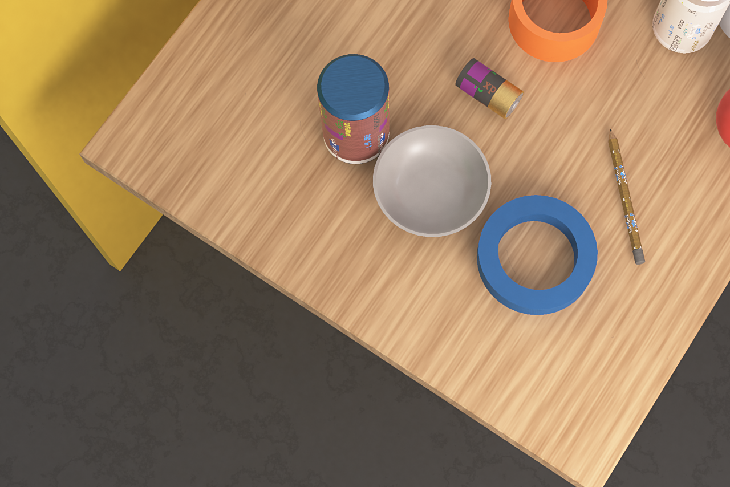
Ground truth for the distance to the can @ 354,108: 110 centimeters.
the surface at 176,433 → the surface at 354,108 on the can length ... 78 centimeters
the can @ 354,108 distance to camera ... 110 centimeters
